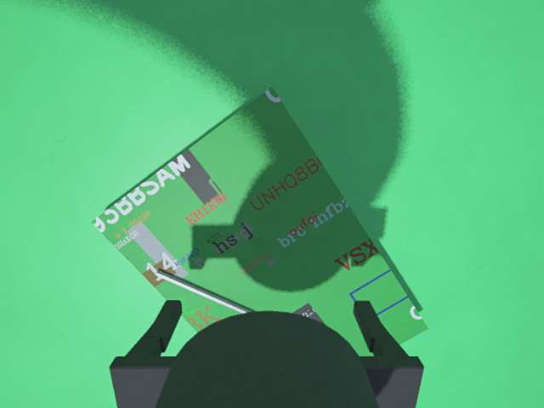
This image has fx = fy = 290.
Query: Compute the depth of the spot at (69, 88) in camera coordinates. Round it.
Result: approx. 17 centimetres
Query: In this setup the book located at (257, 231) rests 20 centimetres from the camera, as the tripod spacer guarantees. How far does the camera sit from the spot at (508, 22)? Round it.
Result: approx. 18 centimetres
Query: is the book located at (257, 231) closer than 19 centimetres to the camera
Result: no
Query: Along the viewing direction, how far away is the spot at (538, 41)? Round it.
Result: approx. 19 centimetres
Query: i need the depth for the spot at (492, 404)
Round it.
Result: approx. 28 centimetres
